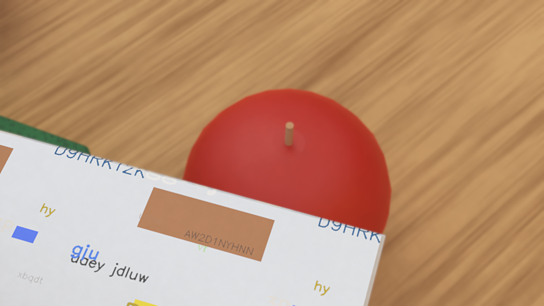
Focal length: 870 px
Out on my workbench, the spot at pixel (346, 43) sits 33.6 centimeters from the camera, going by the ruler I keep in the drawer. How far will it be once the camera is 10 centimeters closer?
23.6 centimeters
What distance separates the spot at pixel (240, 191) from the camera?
24 centimeters
